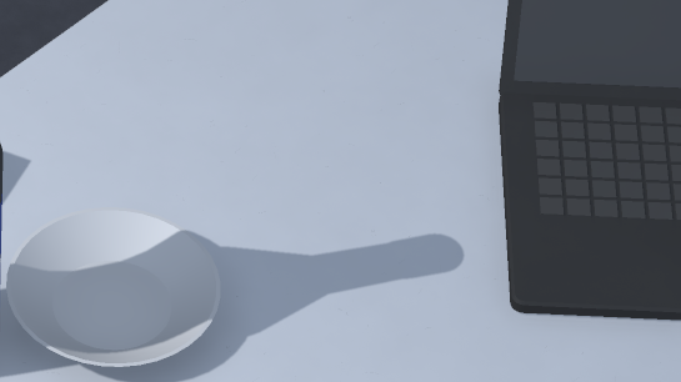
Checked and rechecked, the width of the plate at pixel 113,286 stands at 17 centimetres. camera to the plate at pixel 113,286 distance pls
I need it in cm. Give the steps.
Physical size = 17.0 cm, as given
Endpoints: (6, 287), (220, 287)
Apparent size = 220 - 6 = 214 px
Focal length ≈ 3260 px
Distance = focal length × physical size / apparent size = 3260 × 17.0 / 214 = 259.0 cm
